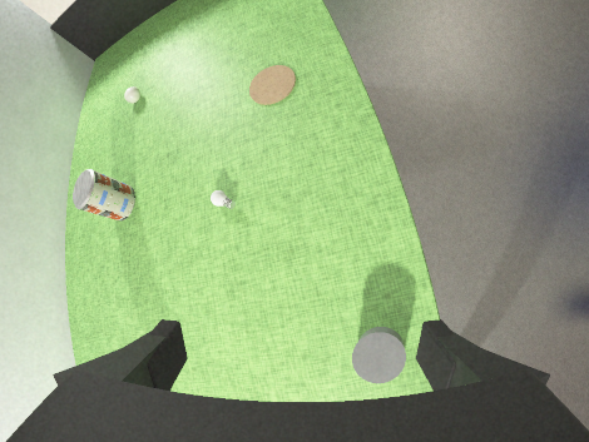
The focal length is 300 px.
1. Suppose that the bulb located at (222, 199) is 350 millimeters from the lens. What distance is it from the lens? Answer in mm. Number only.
350
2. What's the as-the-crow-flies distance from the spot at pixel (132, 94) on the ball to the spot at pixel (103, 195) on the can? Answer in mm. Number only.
227
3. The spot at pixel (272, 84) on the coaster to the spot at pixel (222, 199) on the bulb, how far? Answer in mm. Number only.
177
